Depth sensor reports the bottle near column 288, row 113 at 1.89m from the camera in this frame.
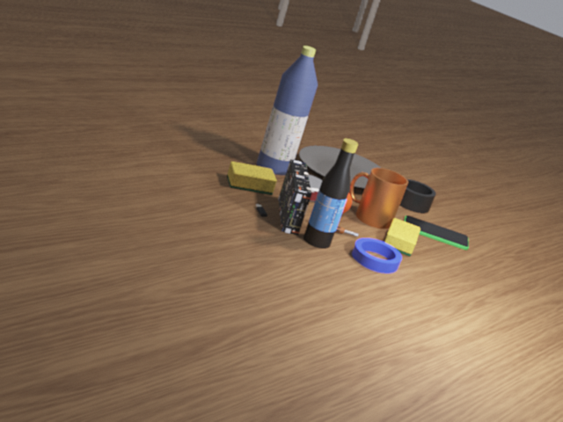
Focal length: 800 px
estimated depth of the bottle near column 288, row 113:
1.89m
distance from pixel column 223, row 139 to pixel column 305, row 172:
0.4m
